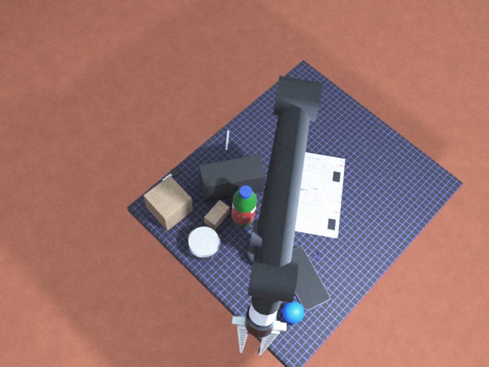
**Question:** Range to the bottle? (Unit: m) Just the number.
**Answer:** 1.3

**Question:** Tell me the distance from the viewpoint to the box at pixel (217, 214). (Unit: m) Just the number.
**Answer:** 1.4

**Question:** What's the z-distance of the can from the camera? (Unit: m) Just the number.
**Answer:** 1.4

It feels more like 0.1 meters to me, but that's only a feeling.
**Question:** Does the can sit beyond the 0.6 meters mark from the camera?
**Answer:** yes

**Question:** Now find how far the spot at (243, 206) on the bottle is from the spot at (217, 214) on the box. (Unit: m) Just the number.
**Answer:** 0.1

